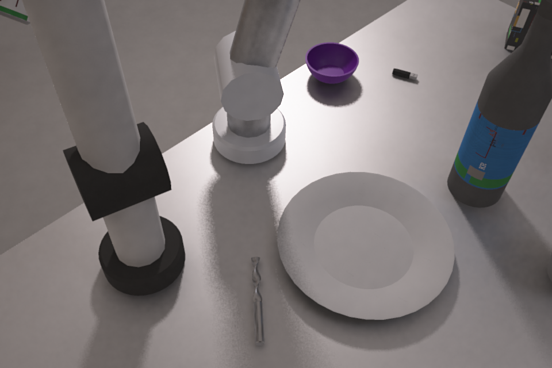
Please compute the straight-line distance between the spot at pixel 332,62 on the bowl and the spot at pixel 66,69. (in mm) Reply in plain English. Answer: Somewhere around 584 mm.
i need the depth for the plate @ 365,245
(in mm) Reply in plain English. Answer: I'd estimate 739 mm.
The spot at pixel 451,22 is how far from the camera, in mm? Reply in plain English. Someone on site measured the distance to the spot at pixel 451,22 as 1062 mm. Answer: It's 1062 mm away.
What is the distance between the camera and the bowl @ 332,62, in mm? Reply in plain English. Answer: 971 mm from the camera.
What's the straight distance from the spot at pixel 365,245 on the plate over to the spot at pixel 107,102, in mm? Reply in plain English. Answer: It comes to 388 mm.
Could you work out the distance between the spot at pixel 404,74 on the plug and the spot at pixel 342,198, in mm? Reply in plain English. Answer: It comes to 291 mm.
